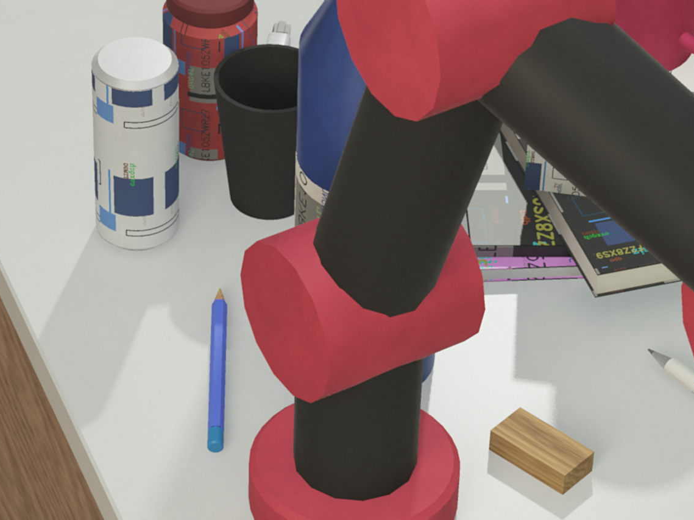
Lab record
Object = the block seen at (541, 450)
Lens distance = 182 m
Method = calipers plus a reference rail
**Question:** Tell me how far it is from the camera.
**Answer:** 182 m can't be right. It looks like about 182 centimetres.

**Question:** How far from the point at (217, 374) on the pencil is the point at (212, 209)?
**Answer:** 17 centimetres

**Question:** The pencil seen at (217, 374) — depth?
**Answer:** 187 centimetres

